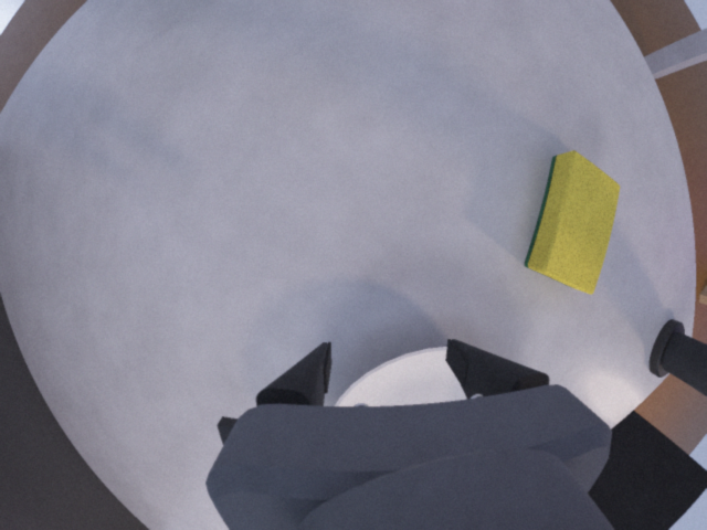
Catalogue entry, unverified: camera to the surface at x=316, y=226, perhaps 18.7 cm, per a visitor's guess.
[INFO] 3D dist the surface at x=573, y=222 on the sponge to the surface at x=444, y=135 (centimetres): 13.1
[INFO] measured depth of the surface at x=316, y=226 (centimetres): 22.4
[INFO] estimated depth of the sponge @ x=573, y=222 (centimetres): 18.8
